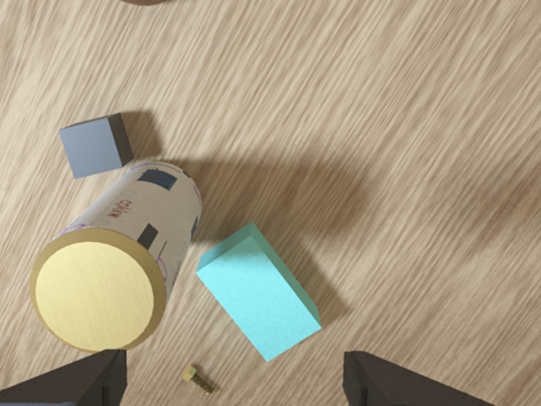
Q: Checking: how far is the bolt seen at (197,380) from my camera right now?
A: 36.3 cm
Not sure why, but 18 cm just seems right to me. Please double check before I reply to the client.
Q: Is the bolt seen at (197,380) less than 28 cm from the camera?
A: no
